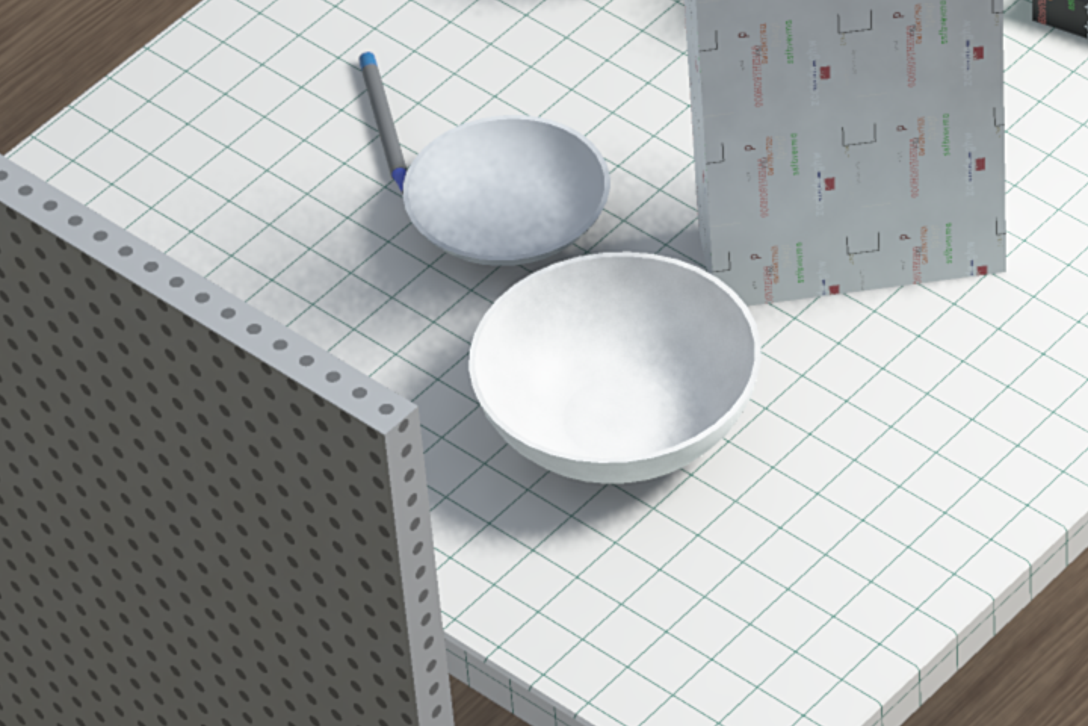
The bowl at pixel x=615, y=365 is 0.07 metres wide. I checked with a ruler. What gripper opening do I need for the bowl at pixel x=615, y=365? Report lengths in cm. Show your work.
Physical size = 7.0 cm (as stated)
There's nothing to calculate: the width is 7.0 cm.
